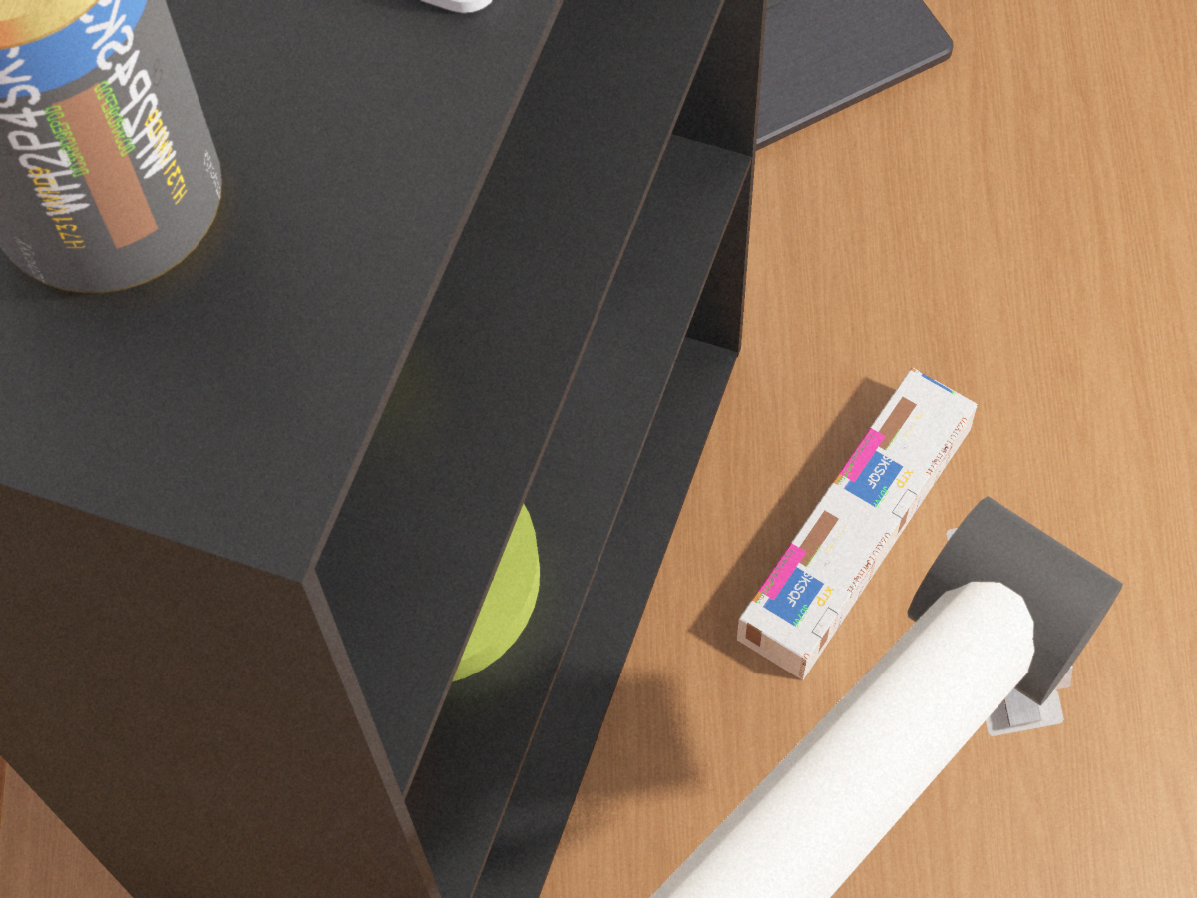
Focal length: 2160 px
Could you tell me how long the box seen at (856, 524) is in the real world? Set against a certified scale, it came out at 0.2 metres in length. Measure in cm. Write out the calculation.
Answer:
Actual size: about 20.0 cm (as stated)
No estimate is needed, so the answer is 20.0 cm.
